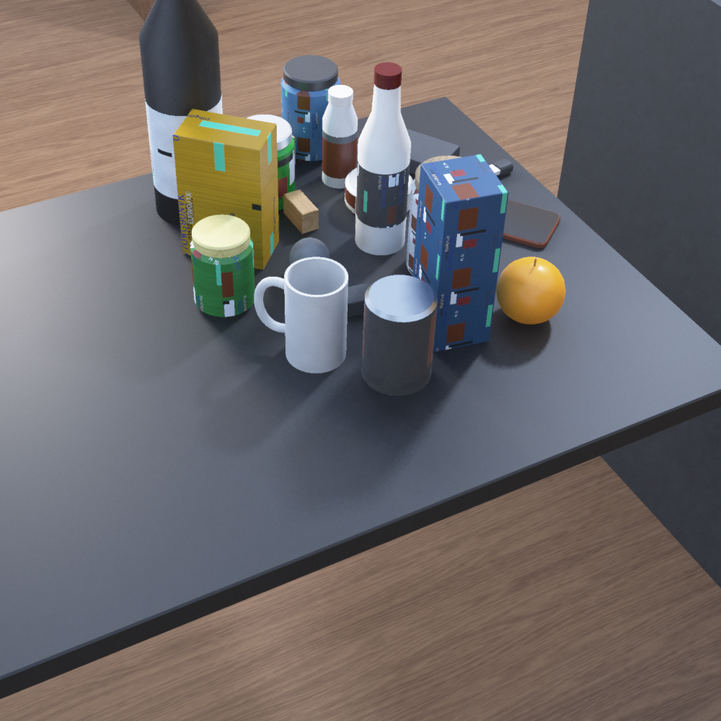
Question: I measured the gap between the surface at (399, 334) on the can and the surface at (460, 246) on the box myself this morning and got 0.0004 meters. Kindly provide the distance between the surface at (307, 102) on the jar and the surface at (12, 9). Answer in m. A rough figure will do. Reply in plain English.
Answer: The distance is about 2 meters.

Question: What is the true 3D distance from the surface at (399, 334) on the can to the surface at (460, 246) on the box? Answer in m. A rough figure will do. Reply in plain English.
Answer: About 0.1 meters, going by the photo. Is 0.0004 meters a typo?

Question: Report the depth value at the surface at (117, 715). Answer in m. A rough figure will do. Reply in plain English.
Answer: That's 1.7 meters.

